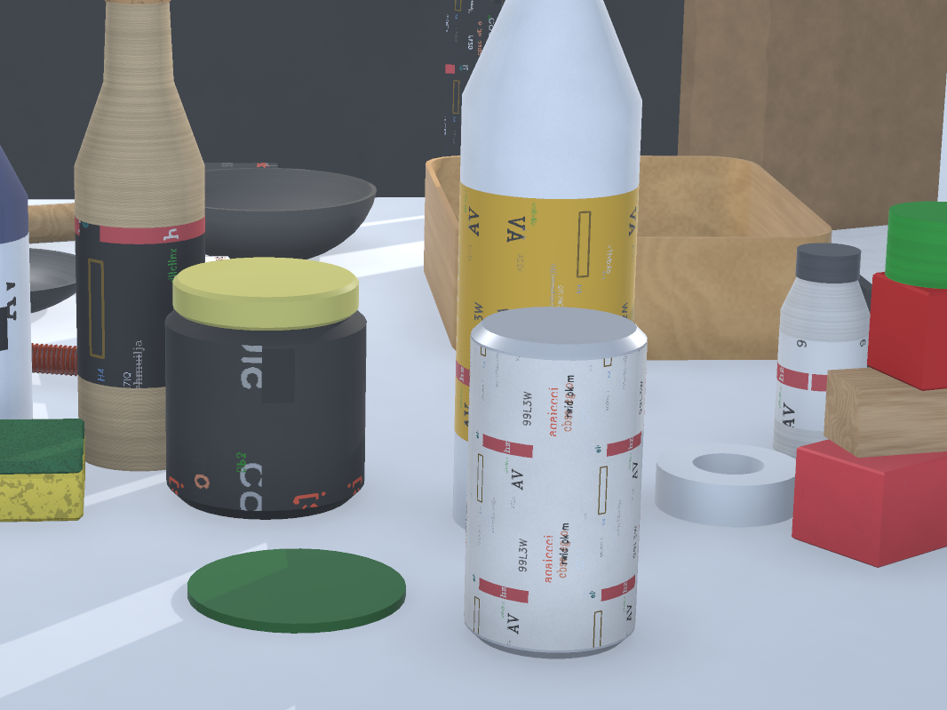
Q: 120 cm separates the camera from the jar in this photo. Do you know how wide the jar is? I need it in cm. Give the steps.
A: Distance = 120.0 cm (as stated)
Edges: (165, 388), (365, 388)
Apparent size = 365 - 165 = 200 px
Focal length ≈ 2510 px
Actual size = distance × apparent size / focal length = 120.0 × 200 / 2510 = 9.6 cm
